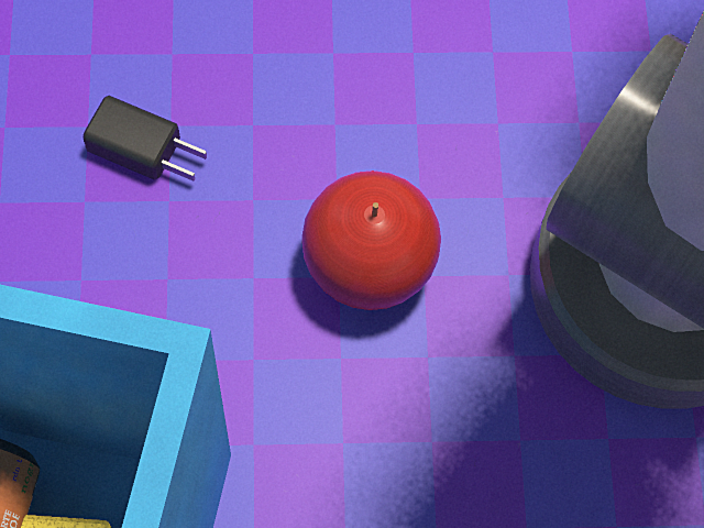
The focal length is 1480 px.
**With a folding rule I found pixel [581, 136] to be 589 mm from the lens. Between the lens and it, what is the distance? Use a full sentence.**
Pixel [581, 136] sits 589 mm from the camera.

